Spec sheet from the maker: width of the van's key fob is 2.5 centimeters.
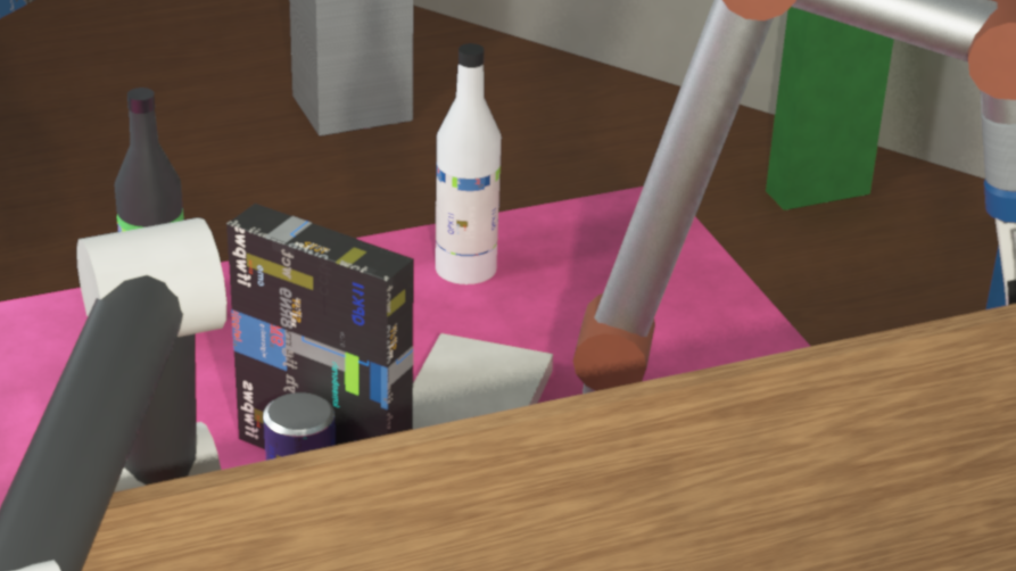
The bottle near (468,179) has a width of 8 centimeters.
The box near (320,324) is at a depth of 219 centimeters.
